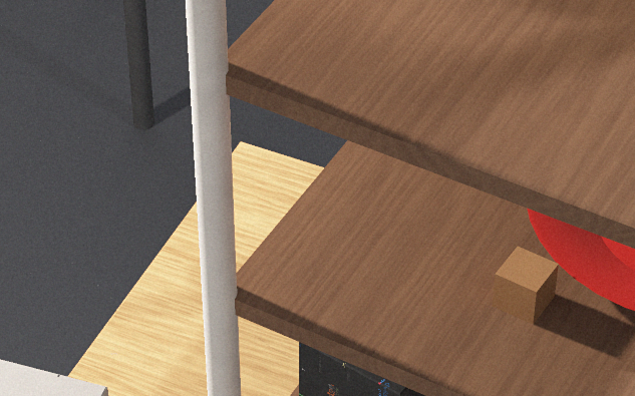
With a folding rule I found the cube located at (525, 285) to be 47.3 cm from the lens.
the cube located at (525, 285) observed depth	47.3 cm
